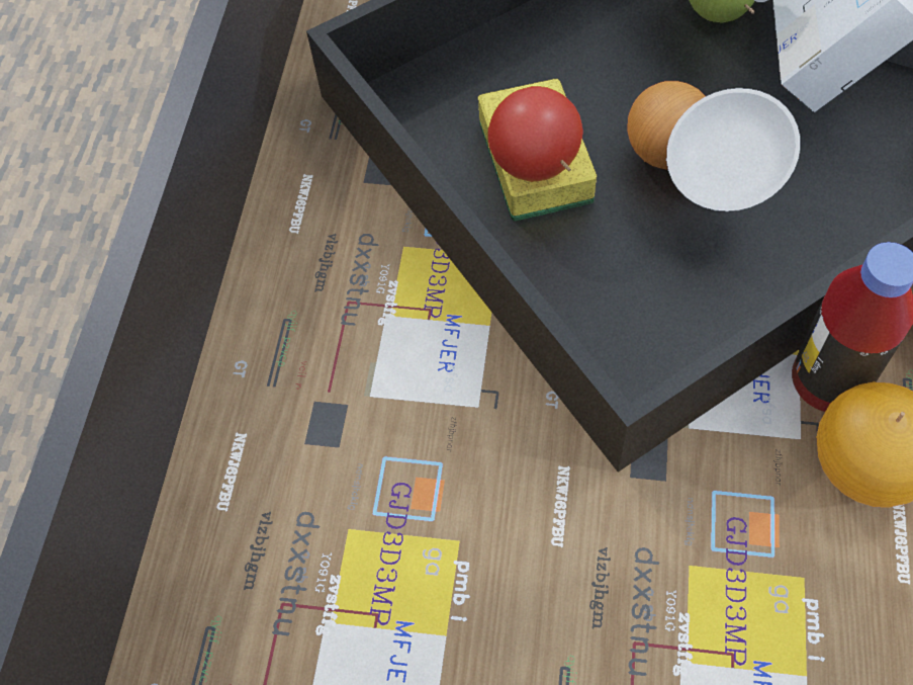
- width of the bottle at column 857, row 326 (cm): 5.3
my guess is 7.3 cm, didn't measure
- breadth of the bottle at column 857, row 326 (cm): 5.3
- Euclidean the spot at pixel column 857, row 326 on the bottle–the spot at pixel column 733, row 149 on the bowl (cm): 18.9
